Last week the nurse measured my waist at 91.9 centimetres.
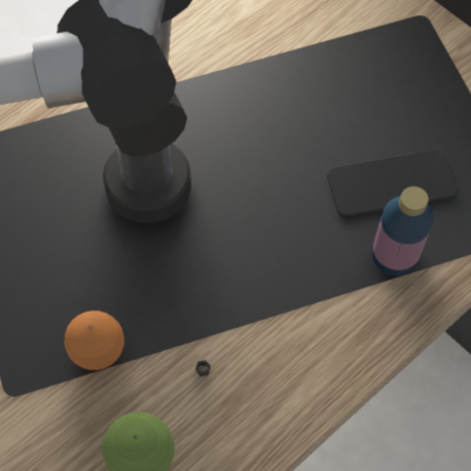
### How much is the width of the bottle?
5.5 centimetres

